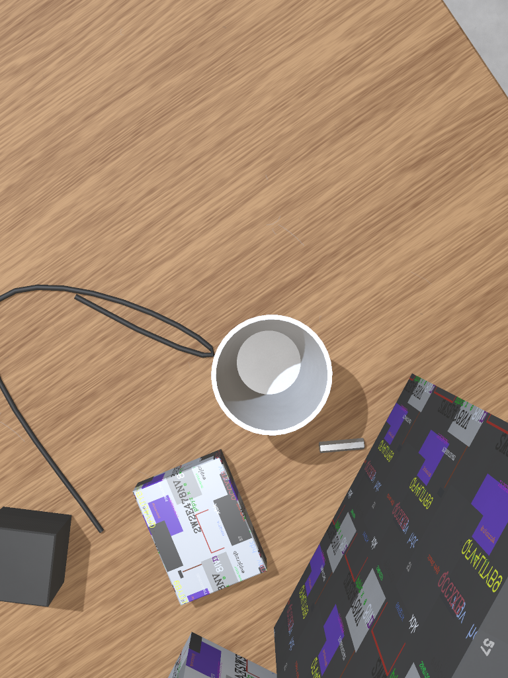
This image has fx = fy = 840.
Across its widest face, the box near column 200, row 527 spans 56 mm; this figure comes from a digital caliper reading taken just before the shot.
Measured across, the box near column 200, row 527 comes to 56 mm.
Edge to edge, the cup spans 61 mm.
